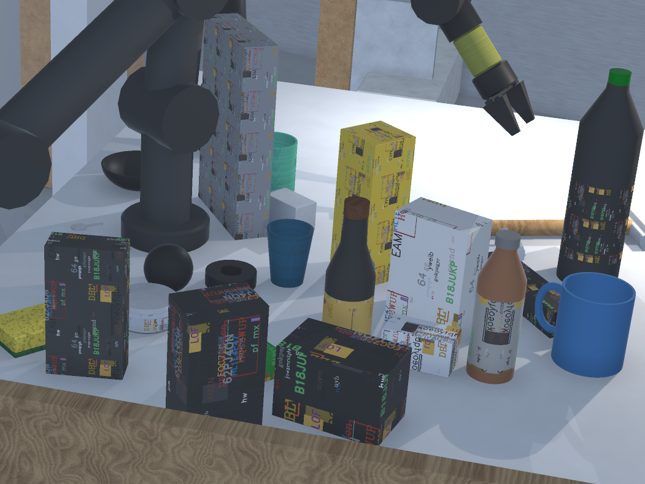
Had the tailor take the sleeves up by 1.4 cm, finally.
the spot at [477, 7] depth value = 512 cm
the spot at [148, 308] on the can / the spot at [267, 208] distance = 34.7 cm
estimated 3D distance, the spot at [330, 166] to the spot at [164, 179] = 45.5 cm
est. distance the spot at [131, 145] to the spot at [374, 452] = 151.3 cm
